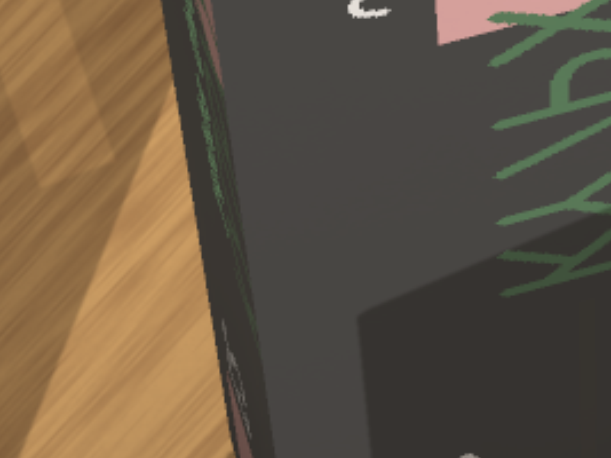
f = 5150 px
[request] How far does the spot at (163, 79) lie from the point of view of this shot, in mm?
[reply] 601 millimetres.
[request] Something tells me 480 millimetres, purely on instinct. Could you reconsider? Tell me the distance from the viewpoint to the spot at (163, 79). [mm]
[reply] 601 millimetres.
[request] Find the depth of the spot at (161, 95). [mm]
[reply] 600 millimetres.
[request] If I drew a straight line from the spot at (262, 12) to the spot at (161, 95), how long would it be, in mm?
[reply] 176 millimetres.
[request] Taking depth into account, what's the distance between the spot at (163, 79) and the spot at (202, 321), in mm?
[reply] 32 millimetres.
